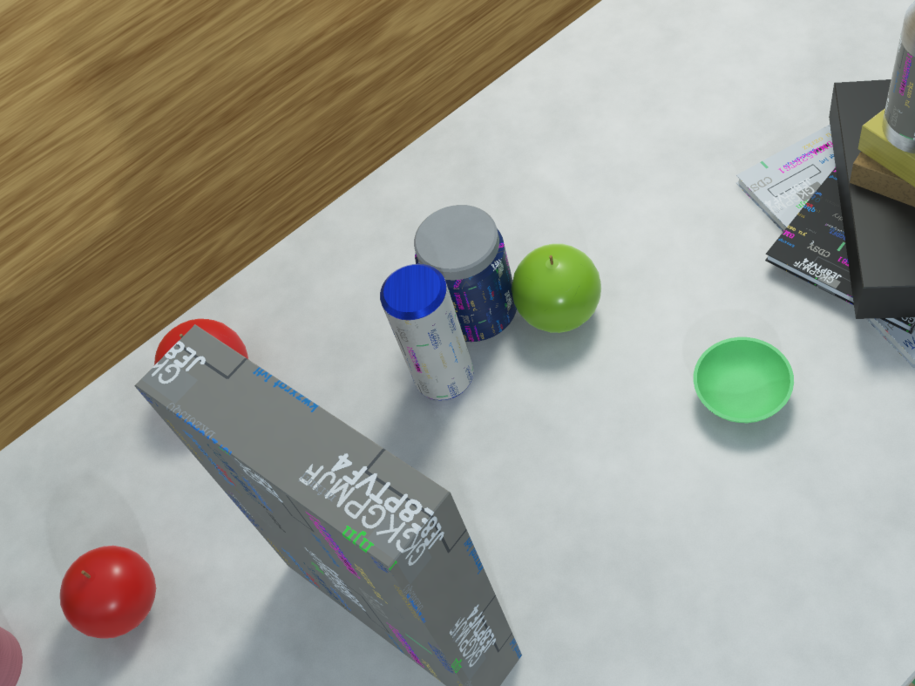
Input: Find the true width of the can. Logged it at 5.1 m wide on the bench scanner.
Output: 5.1 m can't be right. It looks like about 5.1 centimetres.
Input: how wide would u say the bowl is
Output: Approx. 8 centimetres
